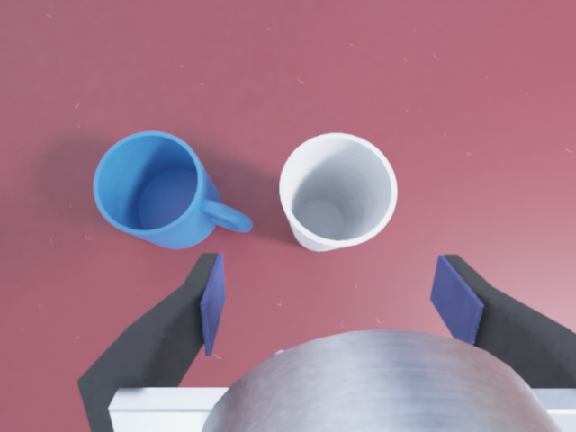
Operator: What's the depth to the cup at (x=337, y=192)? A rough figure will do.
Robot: 30 centimetres
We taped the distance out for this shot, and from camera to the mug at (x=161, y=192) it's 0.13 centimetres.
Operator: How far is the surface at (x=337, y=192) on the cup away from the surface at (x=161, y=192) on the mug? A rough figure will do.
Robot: 16 centimetres
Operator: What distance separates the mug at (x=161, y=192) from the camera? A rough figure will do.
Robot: About 33 centimetres, going by the photo. Is 0.13 centimetres a typo?
